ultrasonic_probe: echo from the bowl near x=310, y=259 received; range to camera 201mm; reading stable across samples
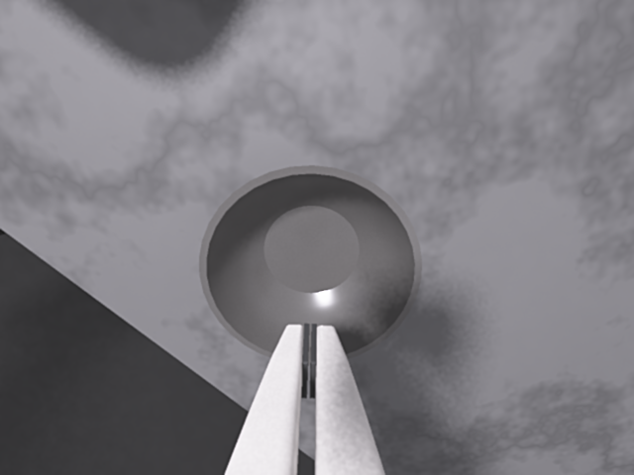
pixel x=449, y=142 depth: 180mm
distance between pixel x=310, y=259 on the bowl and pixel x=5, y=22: 205mm
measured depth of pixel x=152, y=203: 193mm
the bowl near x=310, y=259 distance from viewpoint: 201mm
